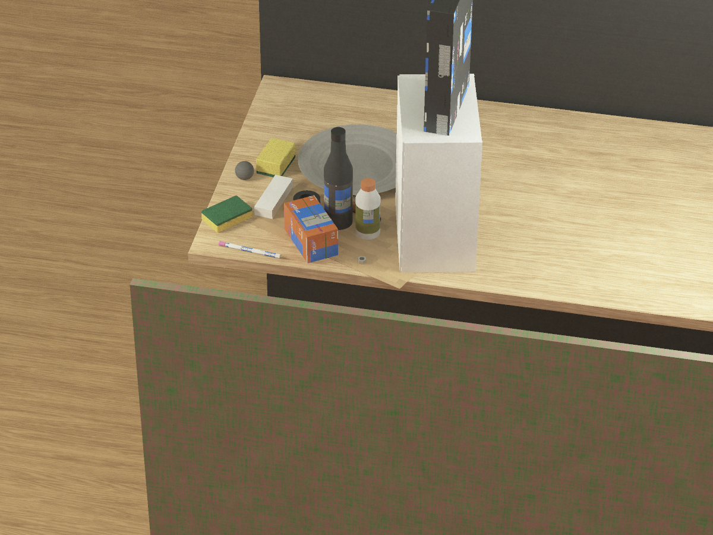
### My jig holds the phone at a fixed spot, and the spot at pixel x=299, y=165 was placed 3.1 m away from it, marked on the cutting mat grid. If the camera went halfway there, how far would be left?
1.55 m.

